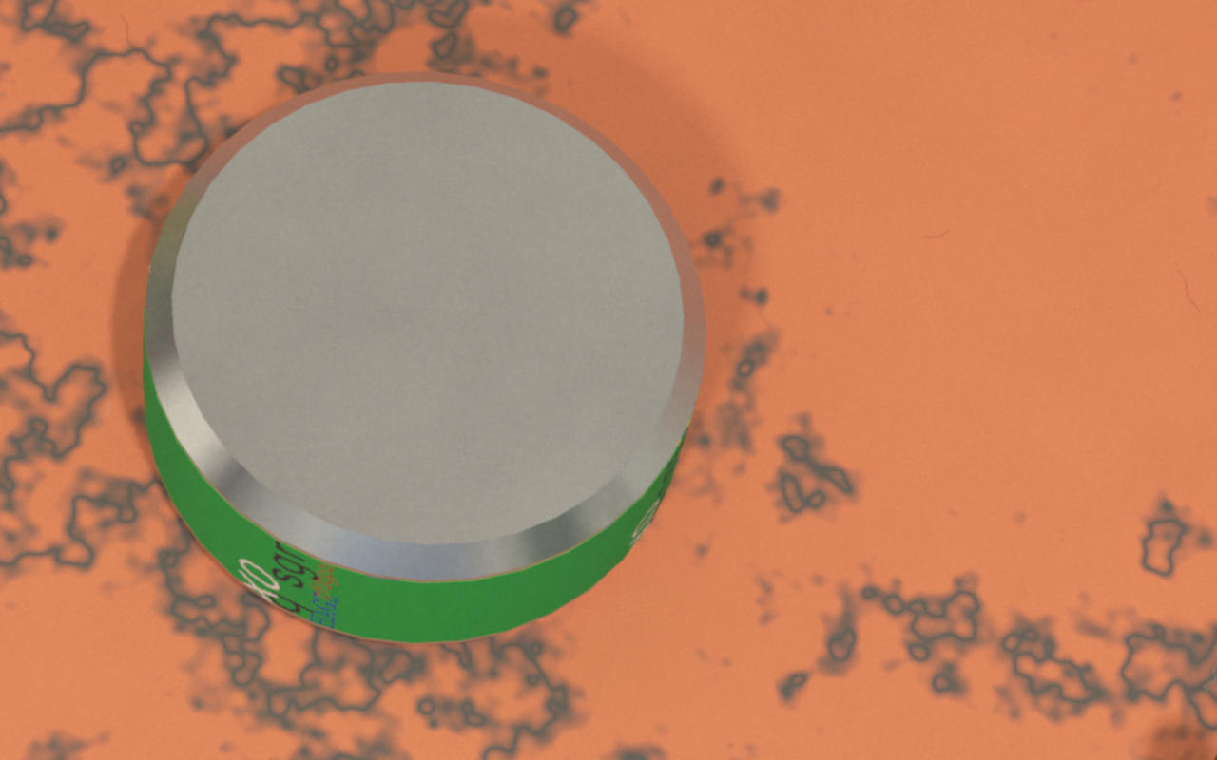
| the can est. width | 8 cm. |
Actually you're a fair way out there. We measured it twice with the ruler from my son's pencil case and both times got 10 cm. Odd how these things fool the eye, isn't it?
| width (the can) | 10 cm. |
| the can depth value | 71 cm. |
